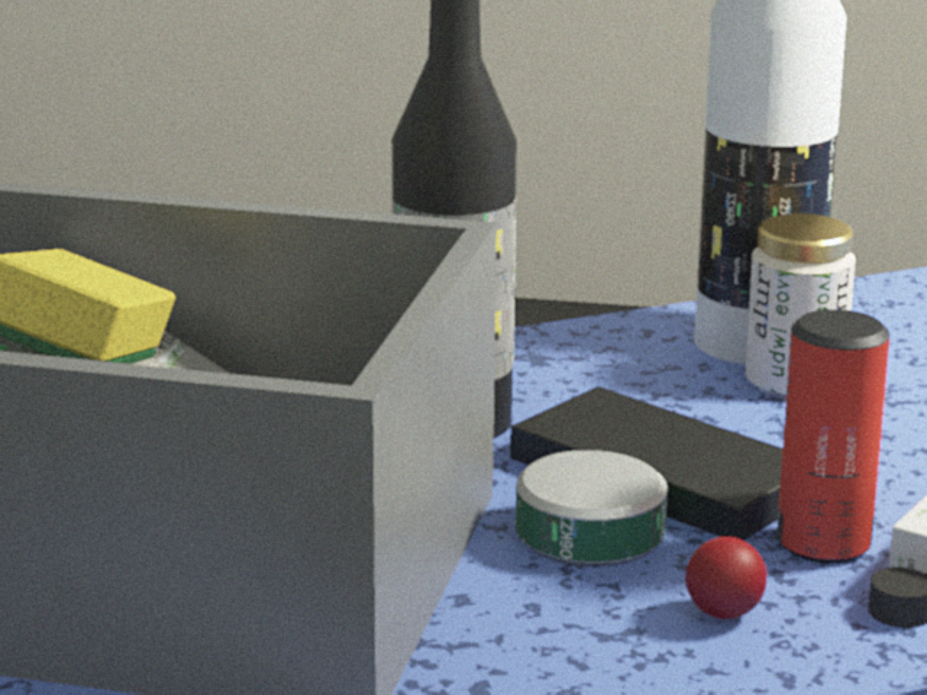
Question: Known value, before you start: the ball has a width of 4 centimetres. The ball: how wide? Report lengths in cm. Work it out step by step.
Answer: Real span: about 4.0 cm (given)
So the width is 4.0 cm.
